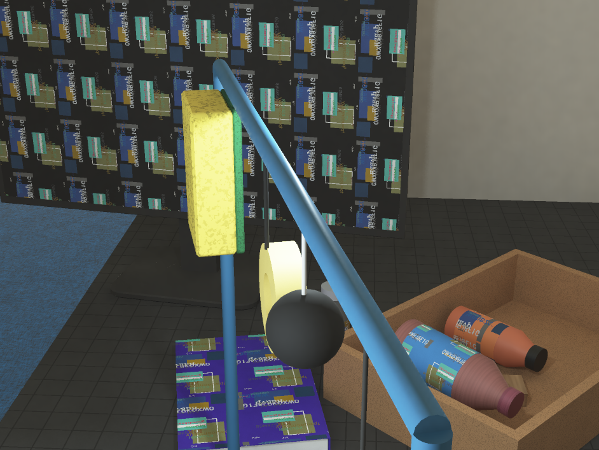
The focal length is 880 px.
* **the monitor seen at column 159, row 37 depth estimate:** 47 inches
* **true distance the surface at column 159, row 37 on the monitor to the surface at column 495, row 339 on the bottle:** 23 inches
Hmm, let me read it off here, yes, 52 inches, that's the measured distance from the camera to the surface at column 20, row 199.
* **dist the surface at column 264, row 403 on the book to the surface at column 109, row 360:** 9 inches
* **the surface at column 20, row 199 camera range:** 52 inches
